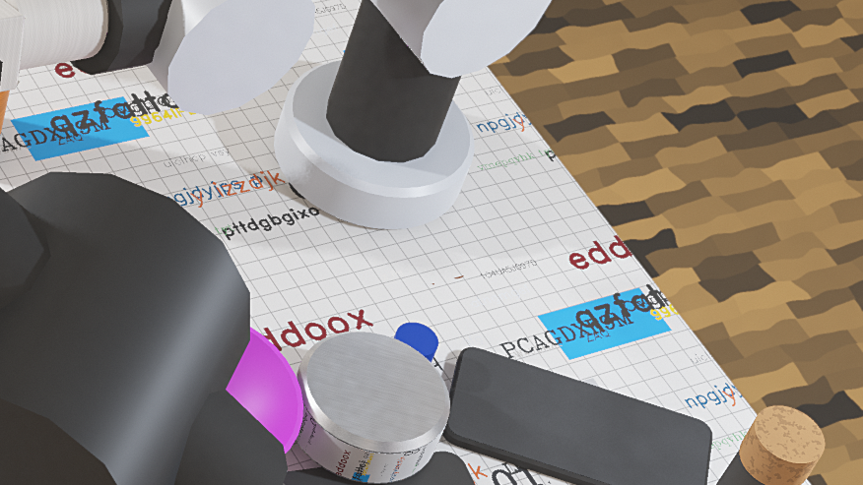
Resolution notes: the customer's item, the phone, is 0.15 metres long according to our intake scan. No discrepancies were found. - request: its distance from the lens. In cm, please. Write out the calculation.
Physical span = 15.0 cm (from the question)
Opposite edges: (450, 391), (707, 474)
Span in pixels = √((707 − 450)² + (474 − 391)²) = 270 px
Focal length ≈ 2510 px
Depth = focal length × physical span ÷ span in pixels = 2510 × 15.0 ÷ 270 = 139.4 cm
